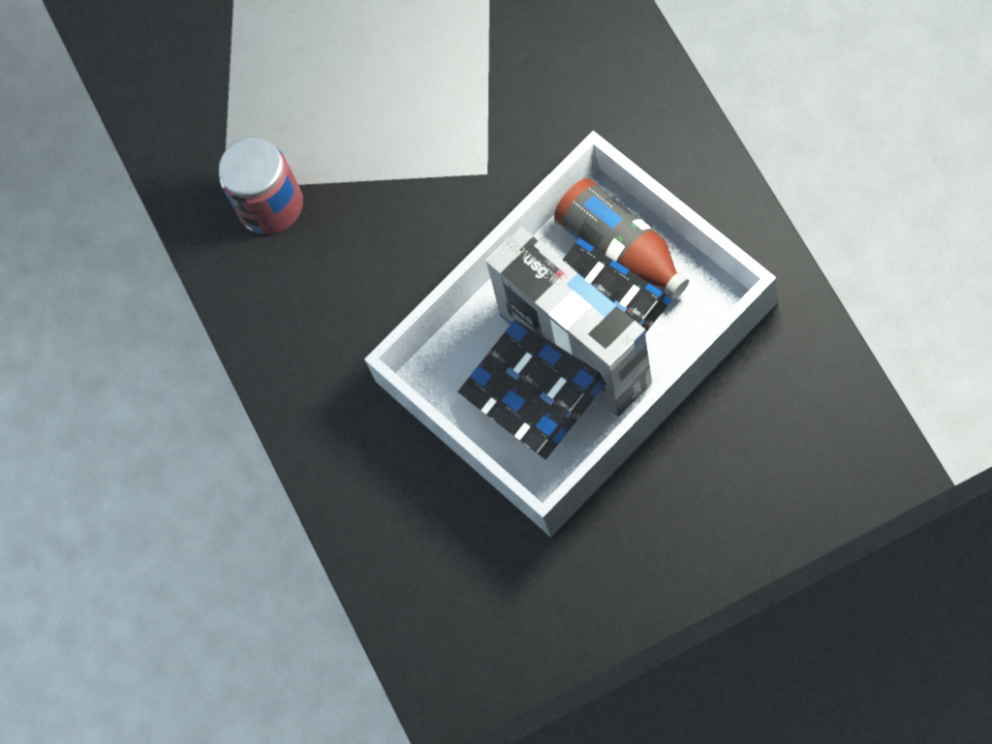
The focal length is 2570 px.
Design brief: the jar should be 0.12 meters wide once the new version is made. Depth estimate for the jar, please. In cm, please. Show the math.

Actual size ≈ 8.2 cm
Opposite edges: (230, 200), (290, 170)
Size in pixels = √((290 - 230)² + (200 - 170)²) = 67 px
Distance = focal length × actual size / size in pixels = 2570 × 8.2 / 67 = 314.5 cm
